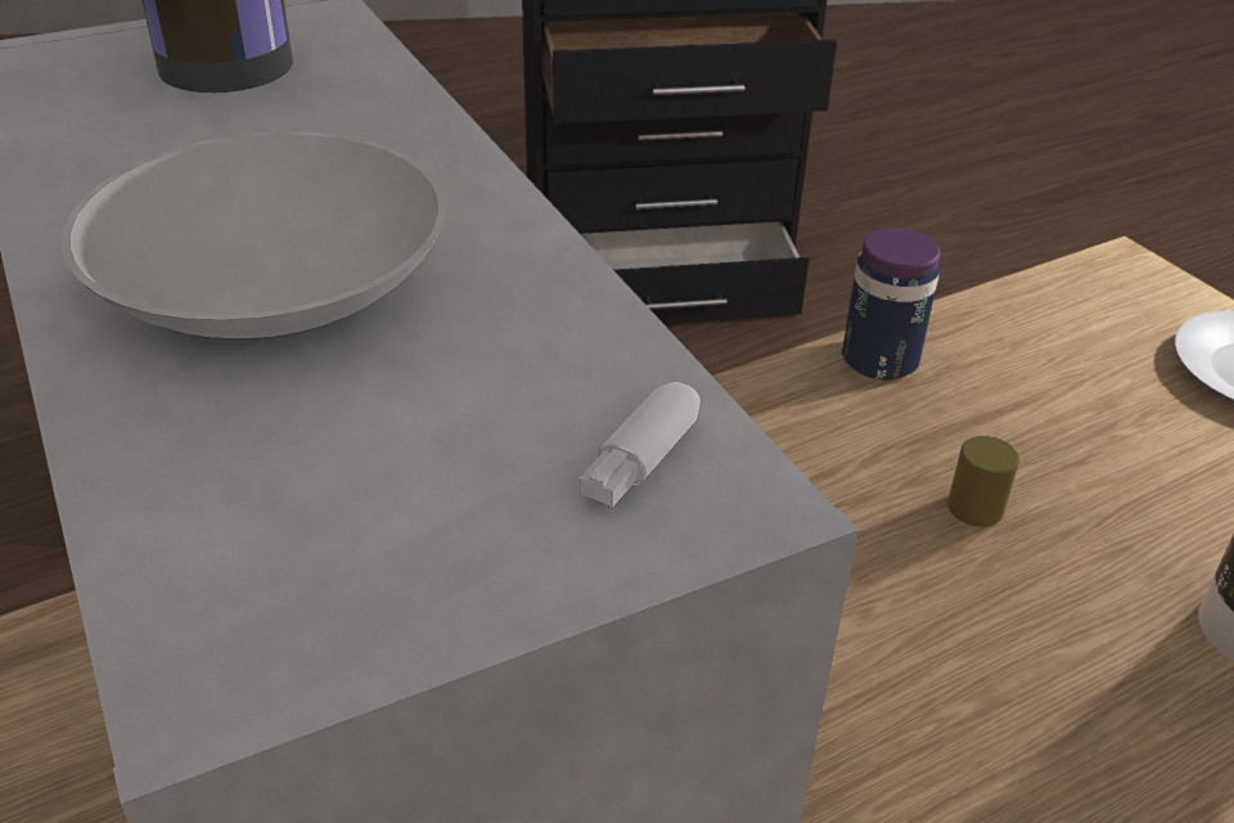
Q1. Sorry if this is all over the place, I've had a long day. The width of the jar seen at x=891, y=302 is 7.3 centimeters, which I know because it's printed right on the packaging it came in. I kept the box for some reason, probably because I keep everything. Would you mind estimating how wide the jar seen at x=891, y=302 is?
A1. 7.3 centimeters

